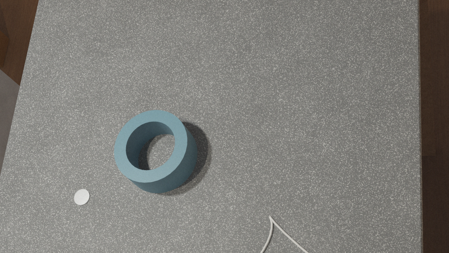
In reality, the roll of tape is 110mm wide.
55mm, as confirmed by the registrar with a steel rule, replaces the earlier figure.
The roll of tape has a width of 55mm.
